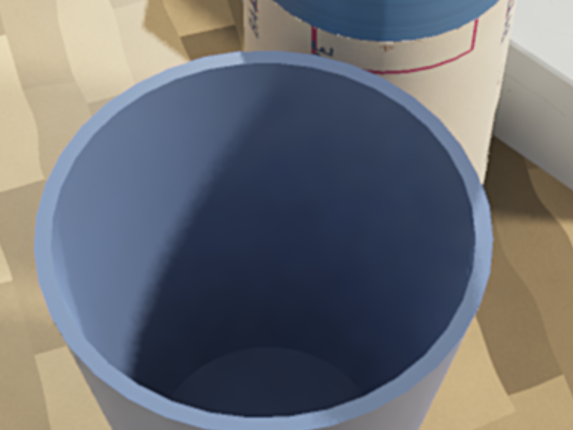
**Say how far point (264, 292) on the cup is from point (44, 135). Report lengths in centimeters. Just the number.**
8.9

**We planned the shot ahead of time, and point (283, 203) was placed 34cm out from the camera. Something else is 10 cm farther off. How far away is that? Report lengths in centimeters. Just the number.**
44

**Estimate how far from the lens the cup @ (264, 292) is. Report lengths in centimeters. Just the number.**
36.3

